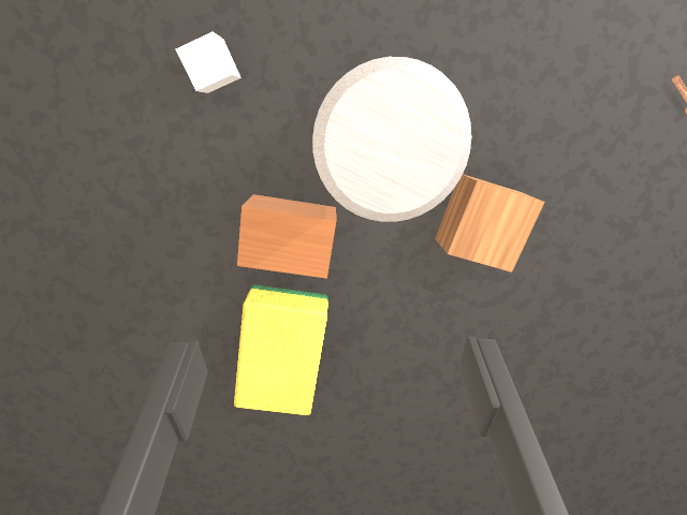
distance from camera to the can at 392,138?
128 millimeters
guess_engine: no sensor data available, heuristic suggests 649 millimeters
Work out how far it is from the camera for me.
128 millimeters
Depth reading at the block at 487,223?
244 millimeters
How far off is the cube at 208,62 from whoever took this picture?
219 millimeters
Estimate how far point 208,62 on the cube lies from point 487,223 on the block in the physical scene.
186 millimeters
